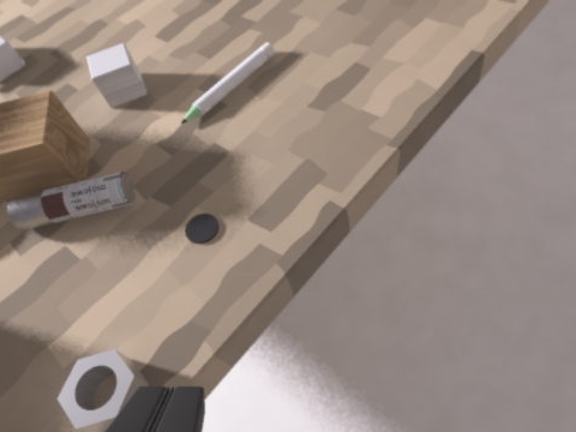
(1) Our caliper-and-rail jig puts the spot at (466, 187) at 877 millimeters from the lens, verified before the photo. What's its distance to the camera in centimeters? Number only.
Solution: 87.7
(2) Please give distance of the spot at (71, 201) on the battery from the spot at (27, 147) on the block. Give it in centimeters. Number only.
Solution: 3.4
